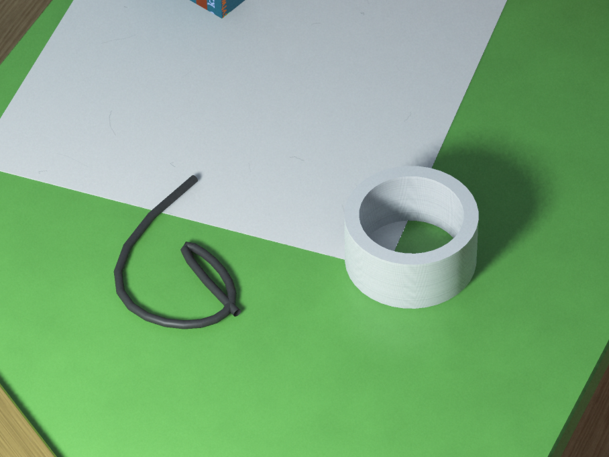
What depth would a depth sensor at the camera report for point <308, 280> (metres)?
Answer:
1.84 m
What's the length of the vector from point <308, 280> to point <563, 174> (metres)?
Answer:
0.22 m
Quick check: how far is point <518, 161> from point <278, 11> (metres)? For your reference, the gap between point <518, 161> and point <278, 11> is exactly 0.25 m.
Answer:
0.25 m
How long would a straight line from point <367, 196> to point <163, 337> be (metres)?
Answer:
0.18 m
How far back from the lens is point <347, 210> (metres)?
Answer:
1.81 m
